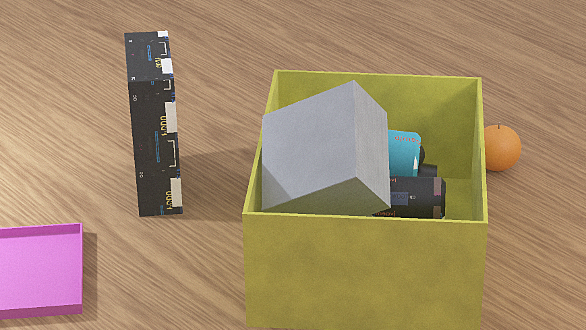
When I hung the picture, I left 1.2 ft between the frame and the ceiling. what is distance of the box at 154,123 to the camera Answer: 6.5 ft
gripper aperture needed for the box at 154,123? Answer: 0.2 ft
